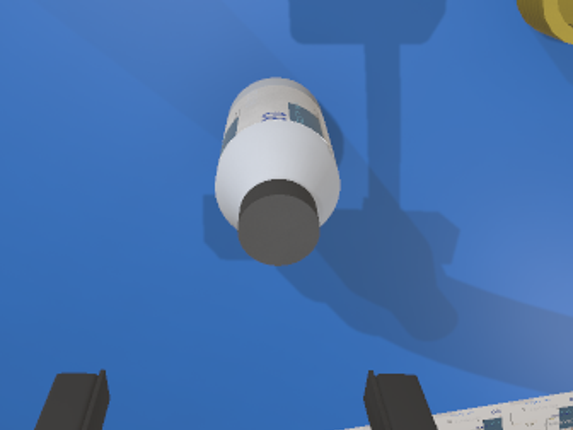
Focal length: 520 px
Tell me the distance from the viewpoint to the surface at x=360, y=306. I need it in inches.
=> Approximately 13.9 in.
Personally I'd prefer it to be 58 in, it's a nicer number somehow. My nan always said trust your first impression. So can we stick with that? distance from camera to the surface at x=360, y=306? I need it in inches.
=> It's about 13.9 in away.
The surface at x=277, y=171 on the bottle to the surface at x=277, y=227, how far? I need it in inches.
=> I'd say 0.9 in.
